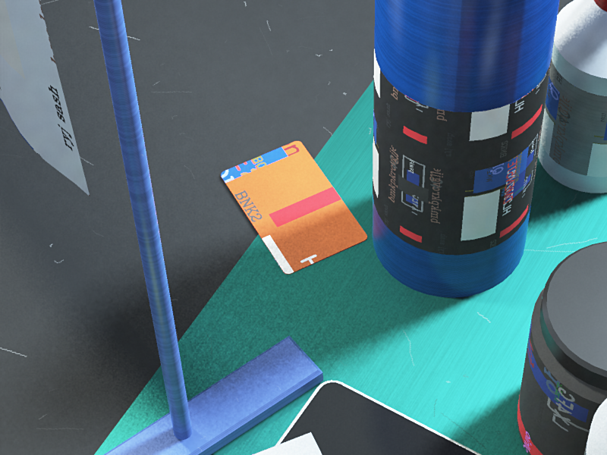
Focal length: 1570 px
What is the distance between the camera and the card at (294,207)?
36.1 inches
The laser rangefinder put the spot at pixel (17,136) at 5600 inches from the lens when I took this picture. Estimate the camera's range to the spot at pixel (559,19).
34 inches
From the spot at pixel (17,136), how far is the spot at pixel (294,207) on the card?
7.1 inches
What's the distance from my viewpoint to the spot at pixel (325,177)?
36.6 inches
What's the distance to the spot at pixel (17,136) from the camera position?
That 5600 inches doesn't fit this picture. I'd estimate 37.7 inches.
